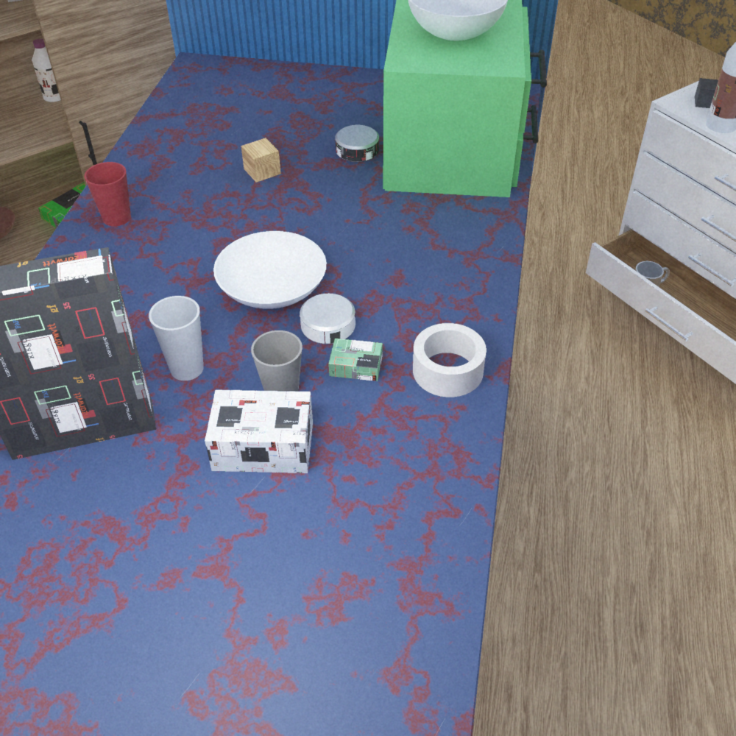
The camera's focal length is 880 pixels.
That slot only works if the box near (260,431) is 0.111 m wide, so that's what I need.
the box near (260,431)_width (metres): 0.137
